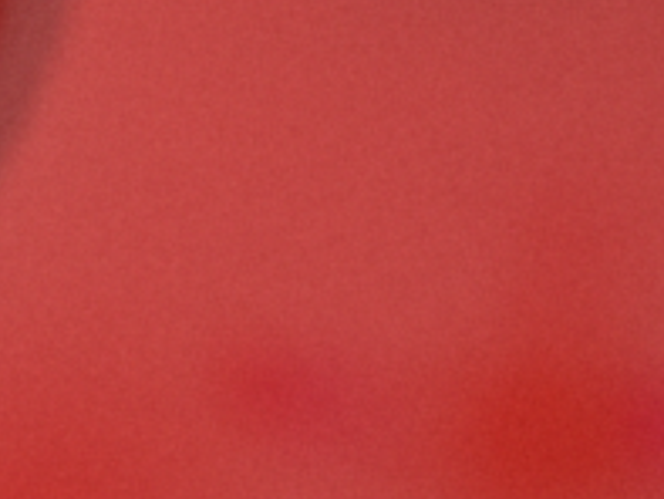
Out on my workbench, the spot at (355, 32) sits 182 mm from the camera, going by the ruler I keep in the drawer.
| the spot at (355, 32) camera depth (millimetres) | 182 |
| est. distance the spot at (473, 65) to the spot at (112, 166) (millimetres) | 71 |
